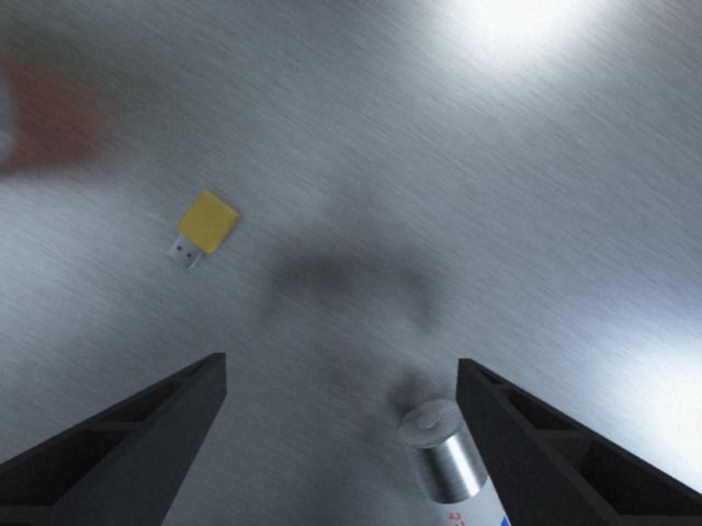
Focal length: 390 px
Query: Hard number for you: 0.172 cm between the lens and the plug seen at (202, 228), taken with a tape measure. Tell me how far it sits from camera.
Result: 0.172 cm can't be right. It looks like about 0.172 m.
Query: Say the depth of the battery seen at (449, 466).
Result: 0.162 m
